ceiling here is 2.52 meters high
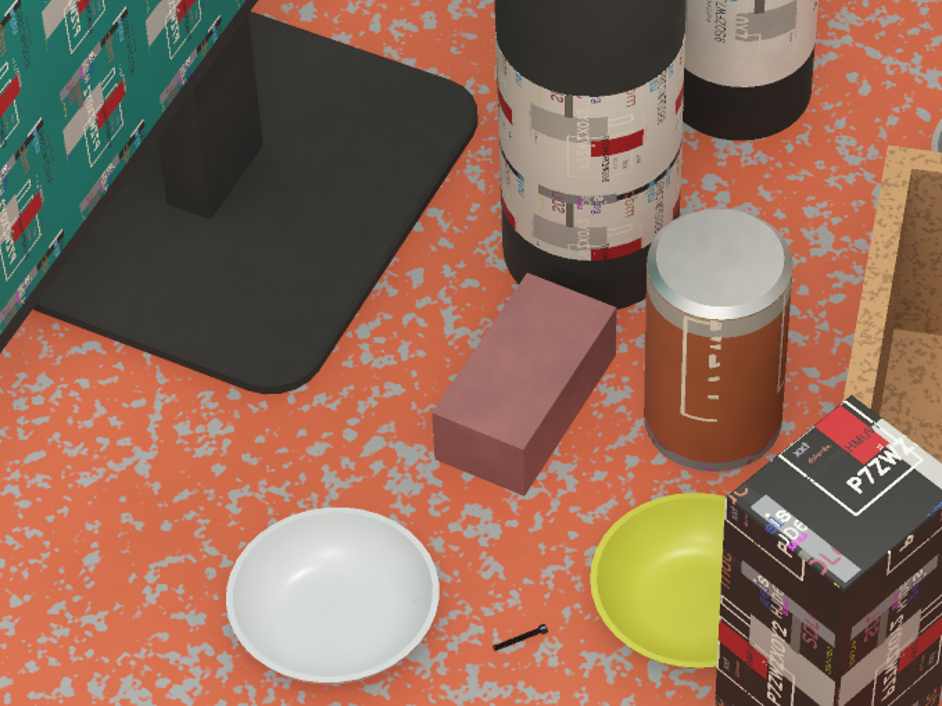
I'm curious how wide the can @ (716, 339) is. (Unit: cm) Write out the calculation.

Distance ≈ 157.9 cm
Endpoints: (645, 338), (787, 342)
Size in pixels = √((787 - 645)² + (342 - 338)²) = 142 px
Focal length ≈ 3460 px
Physical size = distance × size in pixels / focal length = 157.9 × 142 / 3460 = 6.5 cm
